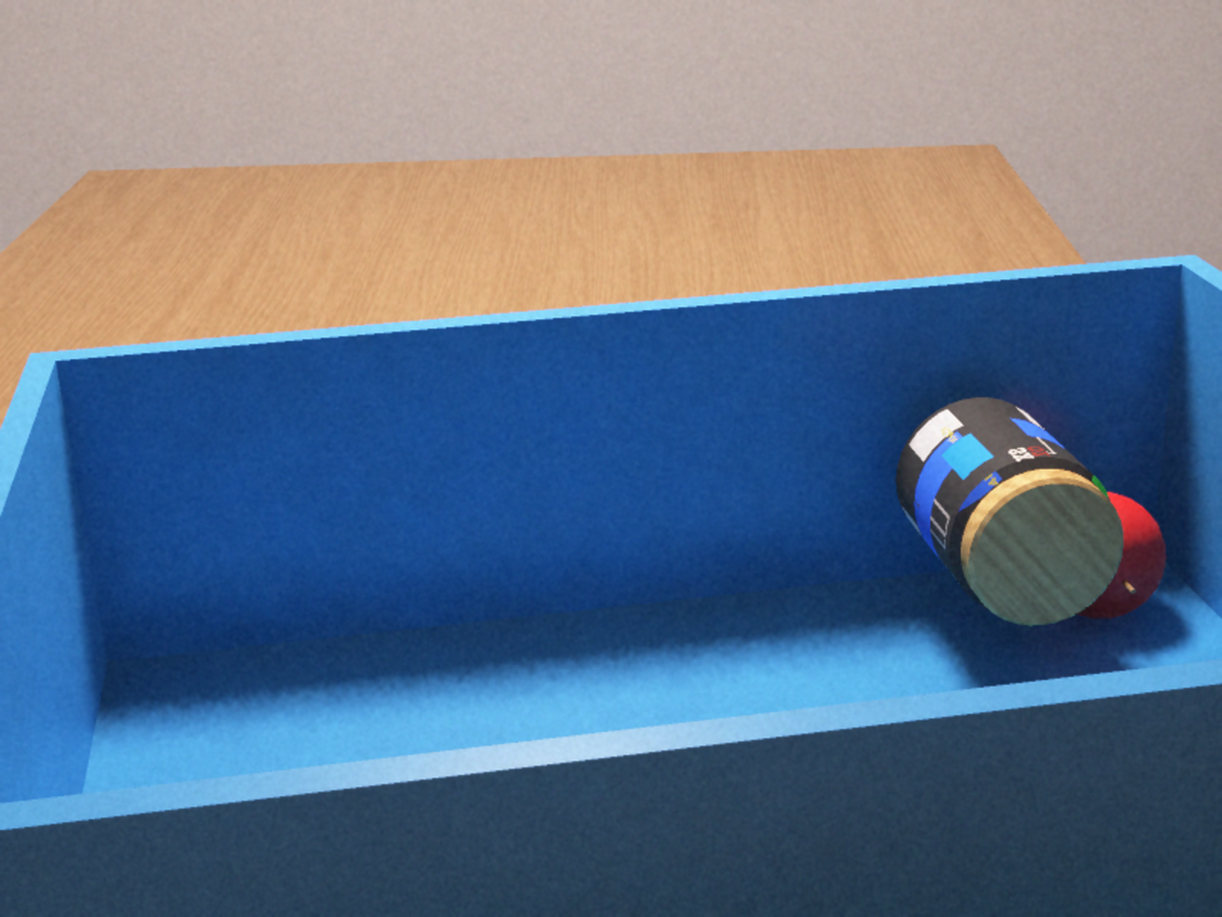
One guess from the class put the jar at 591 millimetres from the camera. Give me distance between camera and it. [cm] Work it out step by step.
Physical size ≈ 7.9 cm
Edge pixels: (949, 571), (1068, 452)
Size in the image = sqrt((1068 - 949)^2 + (571 - 452)^2) = 168 px
Focal length ≈ 1750 px
Distance from the camera = focal length * physical size / size in the image = 1750 * 7.9 / 168 = 82.3 cm
